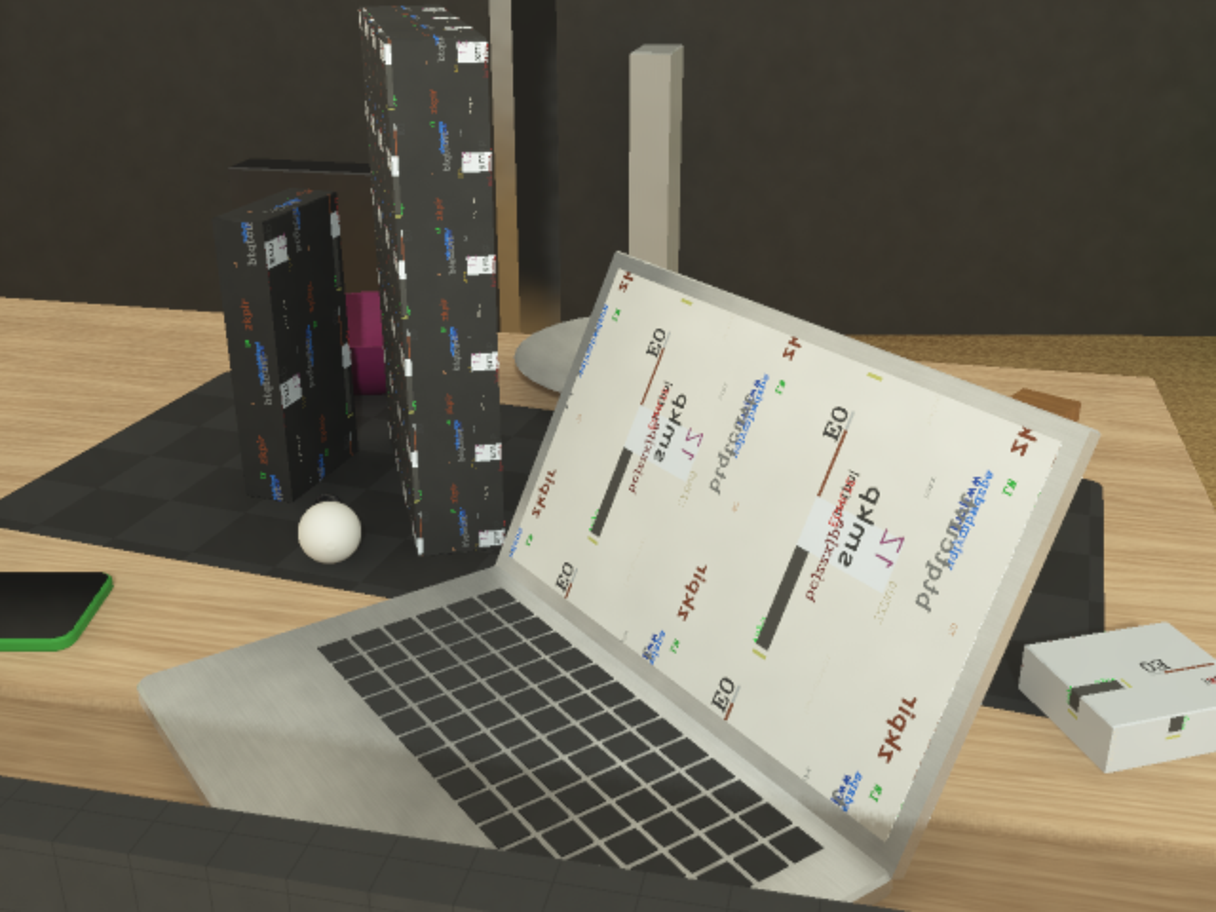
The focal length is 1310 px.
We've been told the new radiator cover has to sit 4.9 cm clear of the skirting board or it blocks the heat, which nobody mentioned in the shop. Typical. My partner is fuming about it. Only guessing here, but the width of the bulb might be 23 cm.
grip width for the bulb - 3.7 cm
